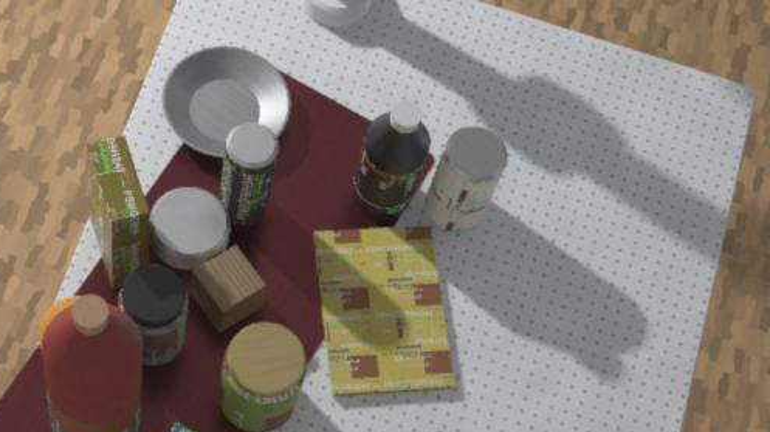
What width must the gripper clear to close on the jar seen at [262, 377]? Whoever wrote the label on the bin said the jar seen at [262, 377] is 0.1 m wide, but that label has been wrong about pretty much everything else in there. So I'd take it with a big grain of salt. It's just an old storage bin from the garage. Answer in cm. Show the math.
Distance from the camera: about 150.7 cm
Endpoints: (223, 367), (301, 387)
Size in the image = sqrt((301 - 223)^2 + (387 - 367)^2) = 81 px
Focal length: about 1550 px
Real size = distance from the camera * size in the image / focal length = 150.7 * 81 / 1550 = 7.9 cm
